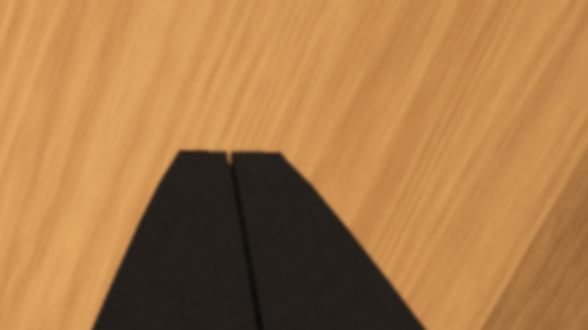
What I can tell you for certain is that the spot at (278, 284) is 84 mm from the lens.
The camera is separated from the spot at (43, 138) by 443 mm.
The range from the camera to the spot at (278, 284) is 84 mm.
